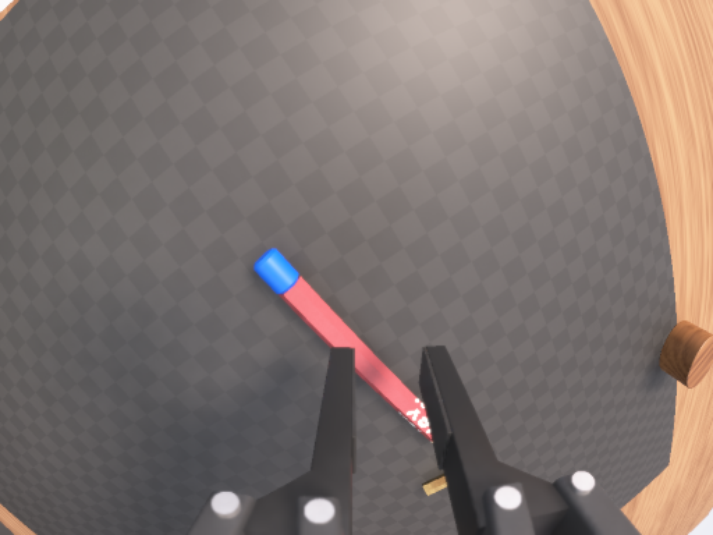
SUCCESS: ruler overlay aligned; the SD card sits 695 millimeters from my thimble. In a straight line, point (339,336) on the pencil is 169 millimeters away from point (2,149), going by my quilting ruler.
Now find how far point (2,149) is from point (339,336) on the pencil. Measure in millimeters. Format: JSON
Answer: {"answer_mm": 169}
